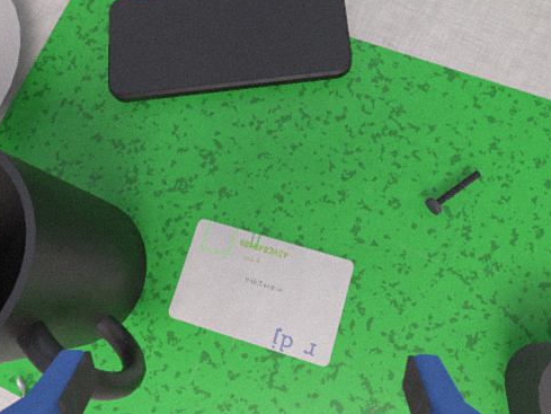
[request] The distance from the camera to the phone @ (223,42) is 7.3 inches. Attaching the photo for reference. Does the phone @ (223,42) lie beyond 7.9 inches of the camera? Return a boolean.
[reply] False
